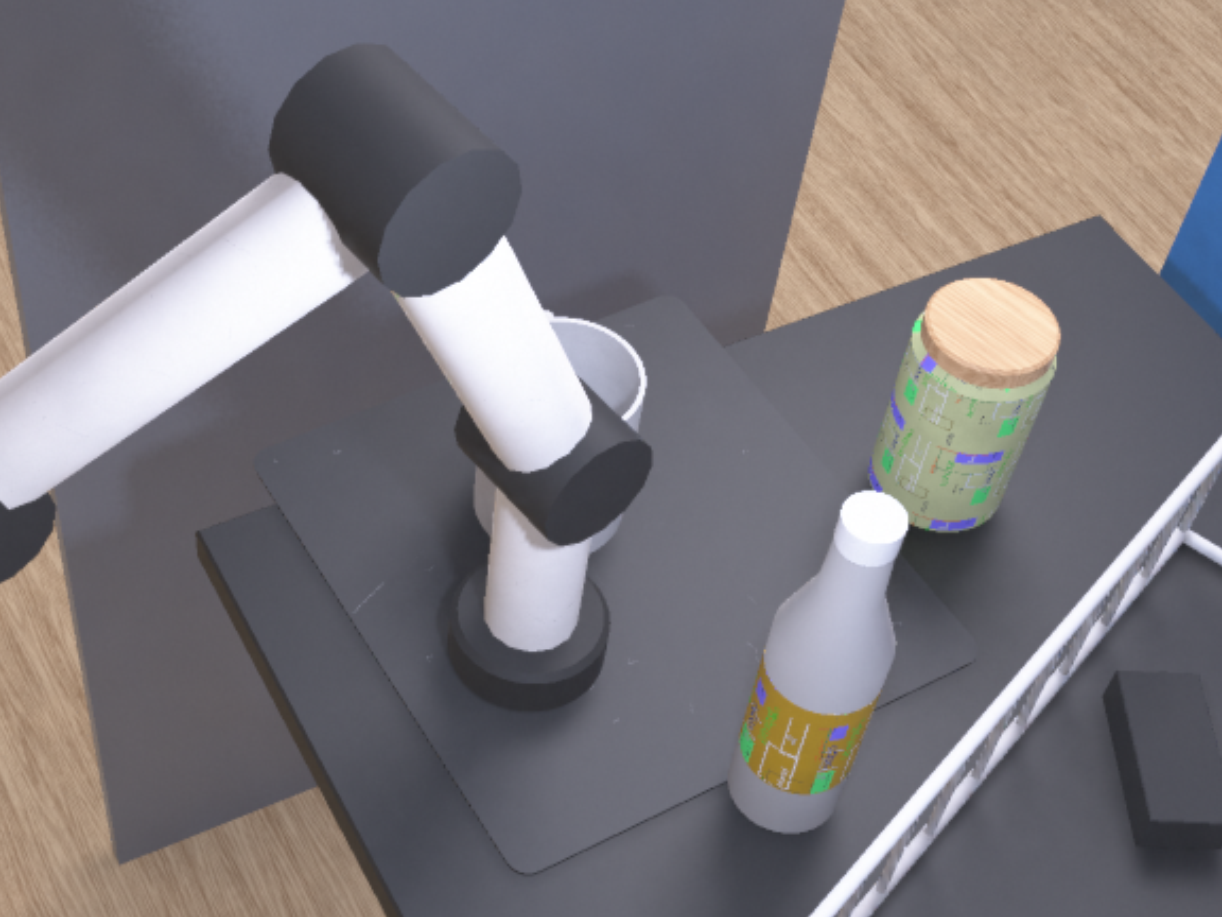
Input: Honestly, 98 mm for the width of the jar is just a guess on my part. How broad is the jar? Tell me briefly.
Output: I'd say 78 mm.
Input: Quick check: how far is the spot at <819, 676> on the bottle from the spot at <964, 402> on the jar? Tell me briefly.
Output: 233 mm or so.
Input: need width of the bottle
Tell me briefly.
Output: I'd put it at 58 mm.
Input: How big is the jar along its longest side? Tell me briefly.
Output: It's 153 mm long.
